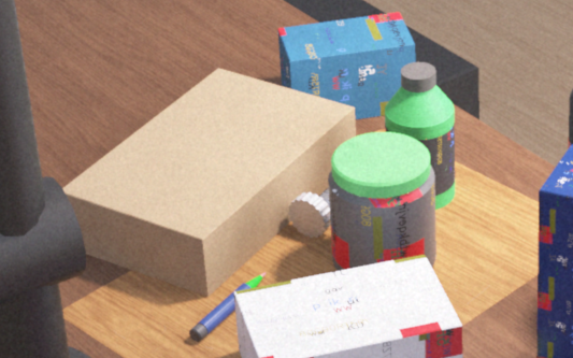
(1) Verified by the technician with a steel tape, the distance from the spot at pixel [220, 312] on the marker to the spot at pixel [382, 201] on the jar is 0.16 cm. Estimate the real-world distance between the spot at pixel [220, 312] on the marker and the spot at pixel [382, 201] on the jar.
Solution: About 0.16 m, going by the photo. Is 0.16 cm a typo?
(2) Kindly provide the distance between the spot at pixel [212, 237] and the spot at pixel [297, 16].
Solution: 0.48 m
